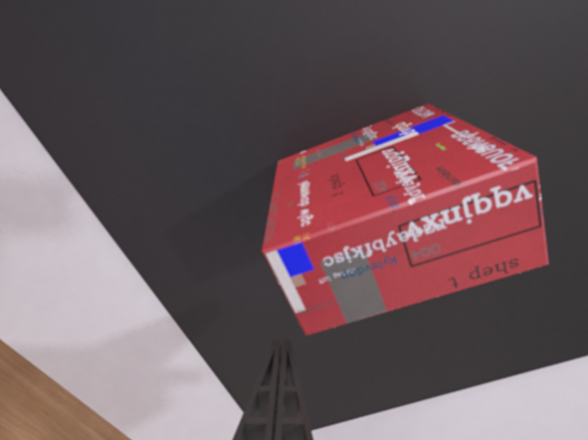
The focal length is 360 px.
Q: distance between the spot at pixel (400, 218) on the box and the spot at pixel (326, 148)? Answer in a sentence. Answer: It's about 7.4 cm.
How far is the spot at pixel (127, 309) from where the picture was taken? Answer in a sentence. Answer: The depth is 21.9 cm.
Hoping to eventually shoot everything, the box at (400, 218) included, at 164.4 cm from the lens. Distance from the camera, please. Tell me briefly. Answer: Roughly 9.3 cm.
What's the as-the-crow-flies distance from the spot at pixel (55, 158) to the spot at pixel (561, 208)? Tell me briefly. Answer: Around 25.1 cm, point to point.
